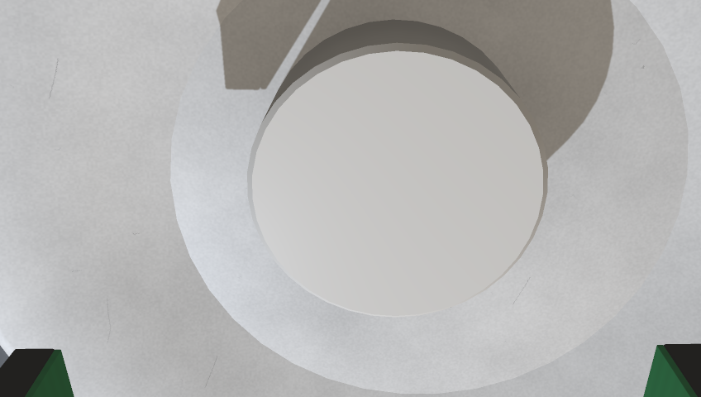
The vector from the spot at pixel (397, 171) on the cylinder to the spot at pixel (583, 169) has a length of 57mm.
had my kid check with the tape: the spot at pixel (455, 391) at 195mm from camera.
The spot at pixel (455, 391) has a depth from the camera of 195mm.
